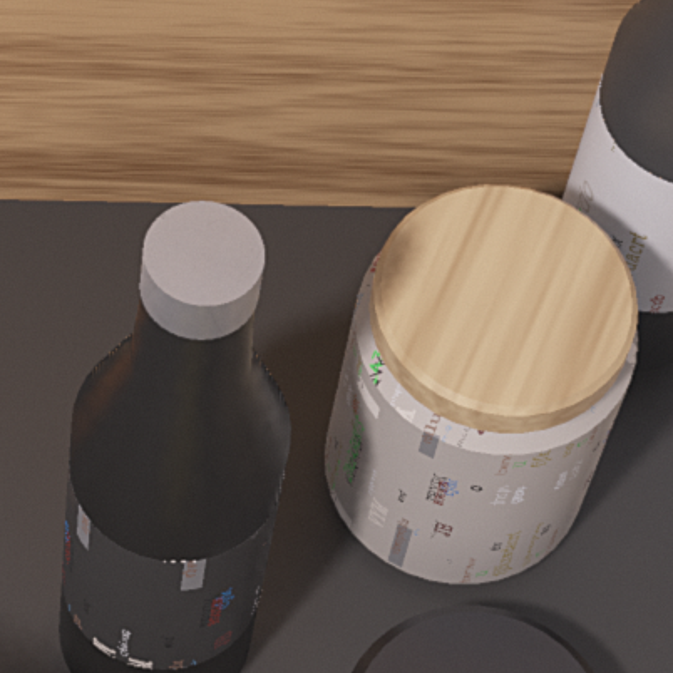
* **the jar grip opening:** 3.2 inches.
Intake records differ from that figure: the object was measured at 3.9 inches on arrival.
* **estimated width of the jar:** 3.9 inches.
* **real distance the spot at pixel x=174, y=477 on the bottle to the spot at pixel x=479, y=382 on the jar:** 5.3 inches.
